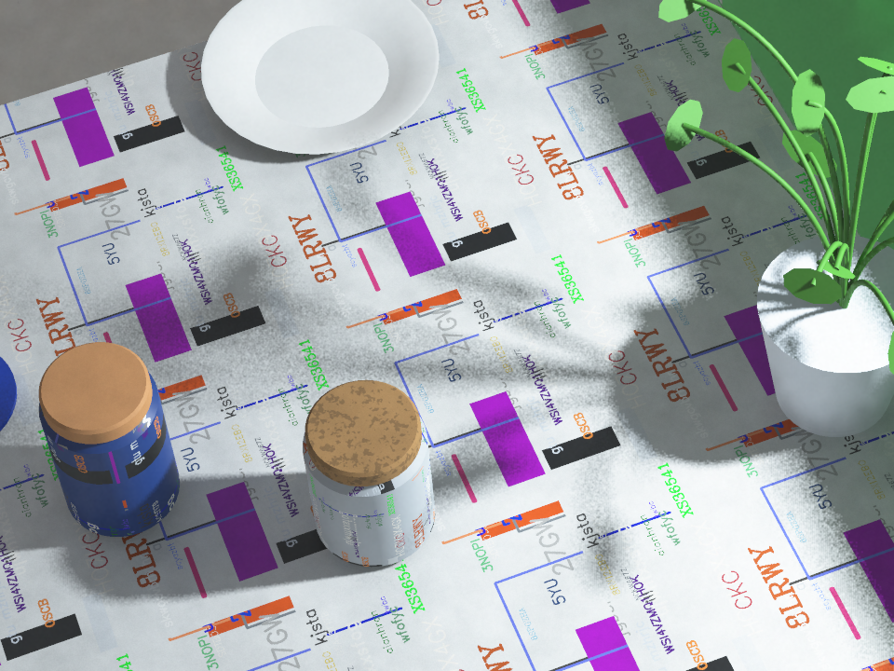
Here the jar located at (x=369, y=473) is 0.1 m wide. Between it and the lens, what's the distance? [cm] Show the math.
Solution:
Real span ≈ 10.0 cm (as stated)
Edge pixels: (308, 480), (429, 465)
Span in the image = √((429 − 308)² + (480 − 465)²) = 122 px
Focal length ≈ 2660 px
Depth = focal length × real span / span in the image = 2660 × 10.0 / 122 = 218.0 cm
